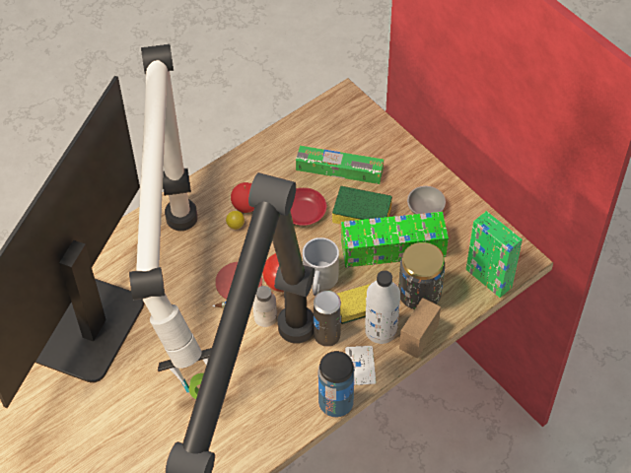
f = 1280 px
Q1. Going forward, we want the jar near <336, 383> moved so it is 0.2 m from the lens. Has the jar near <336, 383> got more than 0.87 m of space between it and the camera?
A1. Yes.

